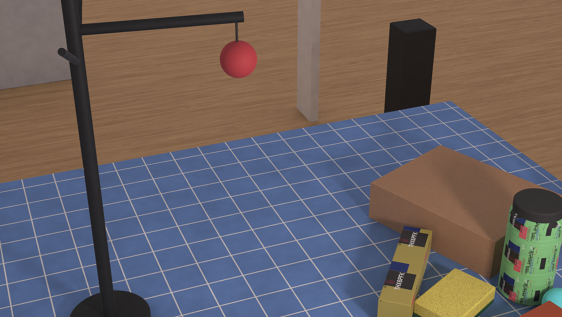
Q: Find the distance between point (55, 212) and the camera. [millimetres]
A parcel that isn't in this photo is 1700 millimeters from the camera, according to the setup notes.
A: 1328 millimeters
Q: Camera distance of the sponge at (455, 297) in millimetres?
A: 1094 millimeters
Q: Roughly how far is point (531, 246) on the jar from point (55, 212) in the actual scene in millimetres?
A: 736 millimeters
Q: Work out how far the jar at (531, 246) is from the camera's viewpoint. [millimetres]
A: 1069 millimeters
